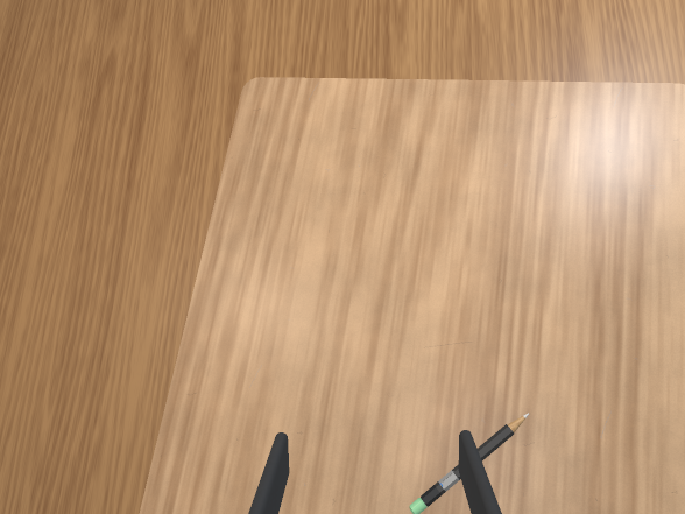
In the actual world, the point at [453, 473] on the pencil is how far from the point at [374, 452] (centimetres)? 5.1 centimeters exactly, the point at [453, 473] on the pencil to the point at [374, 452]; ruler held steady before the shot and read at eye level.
You said it's 5.1 centimeters.
